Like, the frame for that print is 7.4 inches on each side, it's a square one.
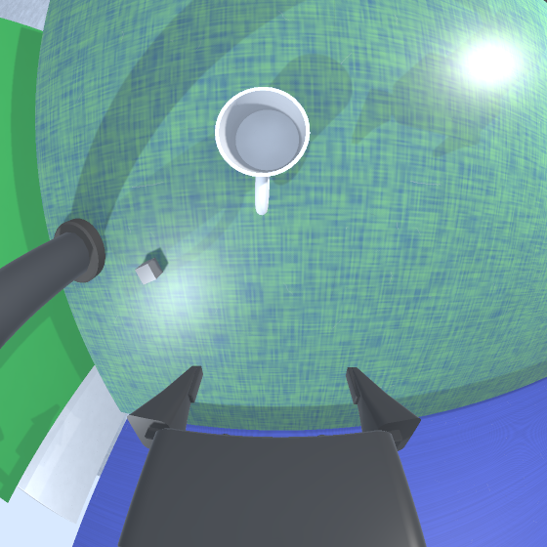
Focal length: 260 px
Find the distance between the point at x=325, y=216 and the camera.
The point at x=325, y=216 sits about 11.2 inches away.

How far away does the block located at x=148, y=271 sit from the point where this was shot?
Maybe 11.5 inches.

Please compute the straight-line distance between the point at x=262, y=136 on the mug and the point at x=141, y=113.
The distance is about 5.7 inches.

